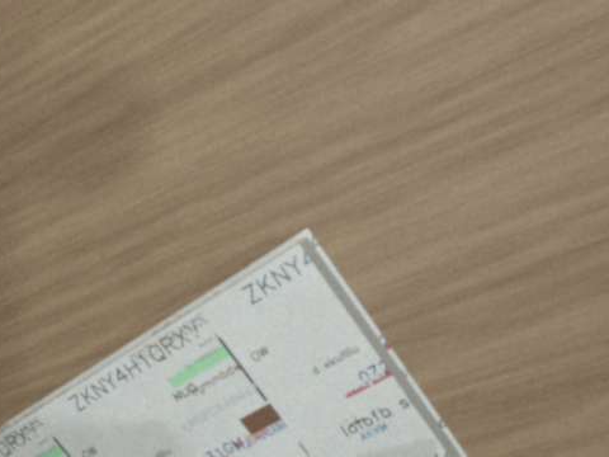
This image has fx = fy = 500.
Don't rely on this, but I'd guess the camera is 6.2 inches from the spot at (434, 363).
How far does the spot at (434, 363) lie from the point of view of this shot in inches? Estimated at 6.5 inches.
